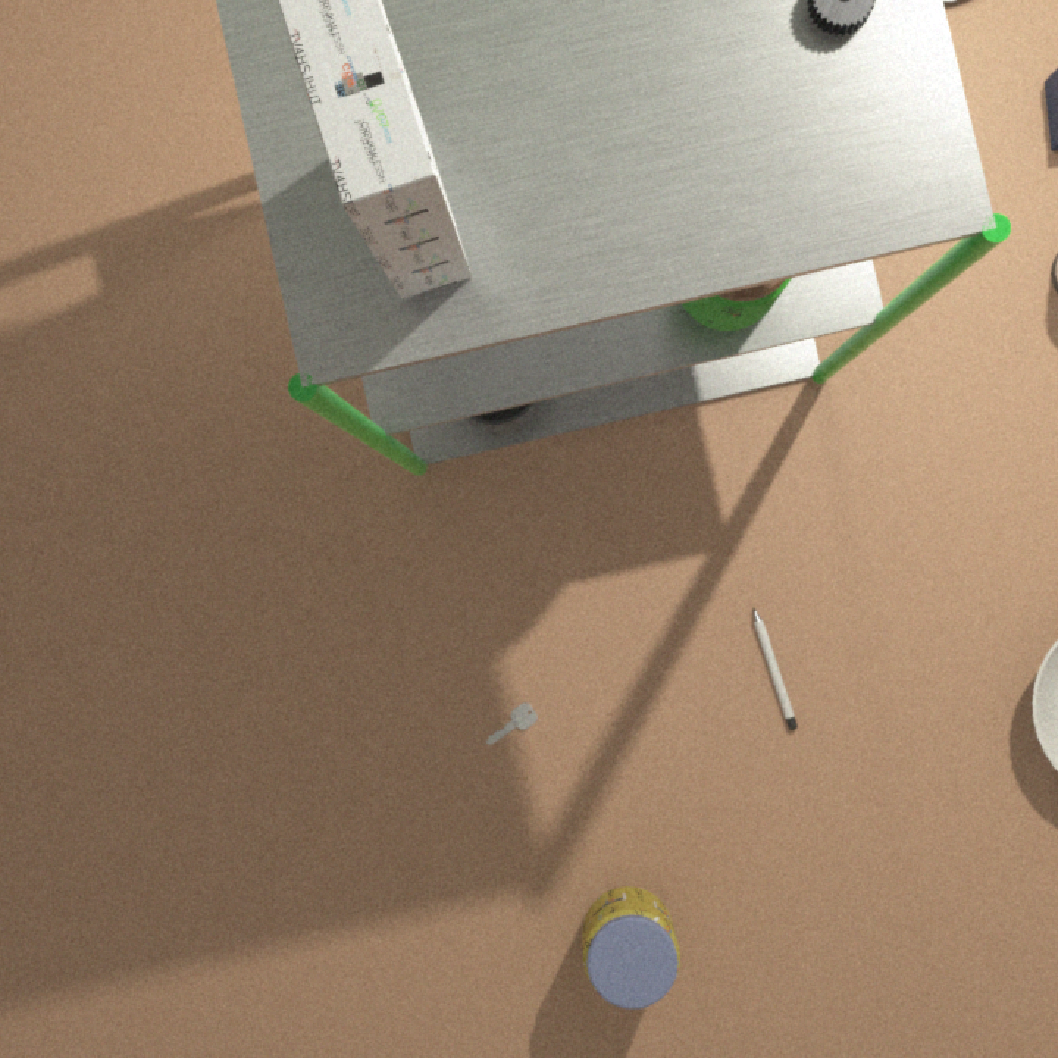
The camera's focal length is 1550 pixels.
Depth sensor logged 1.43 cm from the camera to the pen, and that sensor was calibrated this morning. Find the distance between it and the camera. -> I think there's been a mix-up: it looks like 1.43 meters, not 1.43 cm.
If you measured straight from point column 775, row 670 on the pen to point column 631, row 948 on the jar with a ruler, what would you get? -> 0.29 meters
